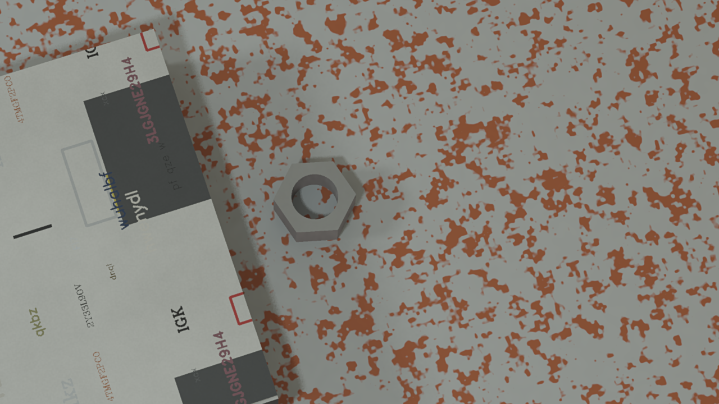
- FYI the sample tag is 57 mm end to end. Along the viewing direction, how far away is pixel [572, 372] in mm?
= 1024
